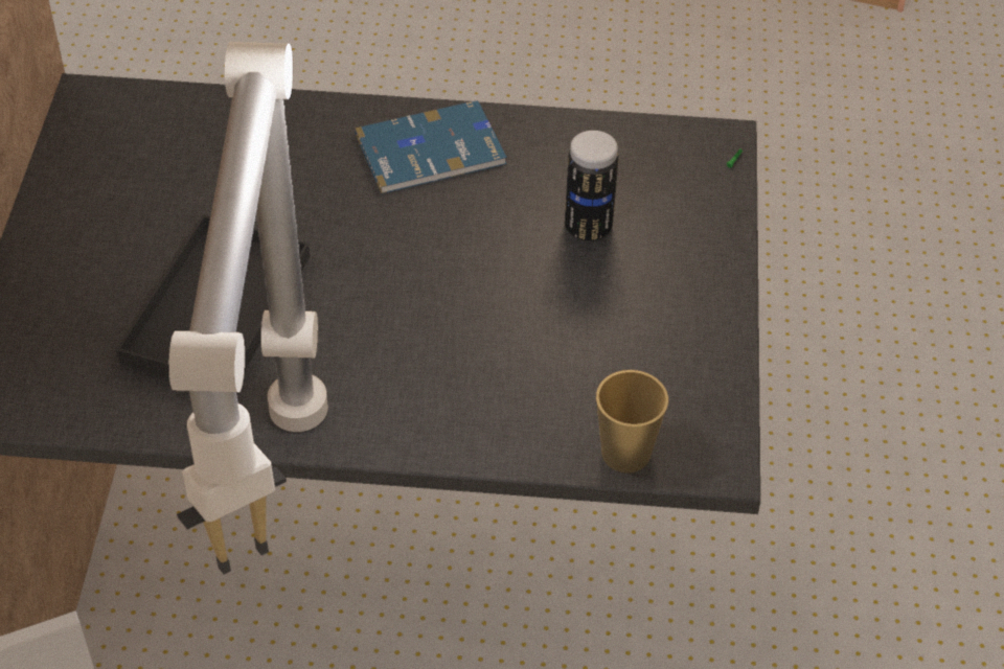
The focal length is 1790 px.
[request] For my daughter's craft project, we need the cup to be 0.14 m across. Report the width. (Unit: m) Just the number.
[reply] 0.07
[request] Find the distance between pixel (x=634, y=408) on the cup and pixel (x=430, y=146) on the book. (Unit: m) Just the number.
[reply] 0.56
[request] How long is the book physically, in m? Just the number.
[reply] 0.18
